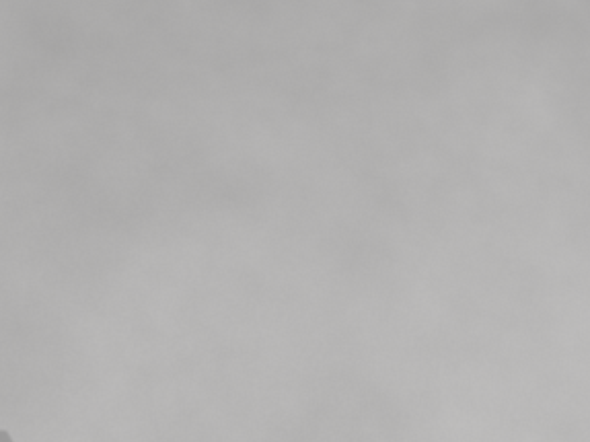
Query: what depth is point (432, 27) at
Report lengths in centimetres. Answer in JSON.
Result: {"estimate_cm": 31.1}
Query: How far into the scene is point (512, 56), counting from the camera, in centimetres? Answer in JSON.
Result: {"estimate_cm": 30.8}
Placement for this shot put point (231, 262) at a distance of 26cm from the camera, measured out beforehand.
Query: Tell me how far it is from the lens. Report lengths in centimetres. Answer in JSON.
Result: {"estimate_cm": 26}
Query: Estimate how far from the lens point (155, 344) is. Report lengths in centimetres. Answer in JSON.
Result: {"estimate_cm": 24.7}
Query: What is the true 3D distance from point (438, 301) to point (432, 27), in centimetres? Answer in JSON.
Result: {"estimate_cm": 9.9}
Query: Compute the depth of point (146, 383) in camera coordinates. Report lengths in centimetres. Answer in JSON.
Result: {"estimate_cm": 24.2}
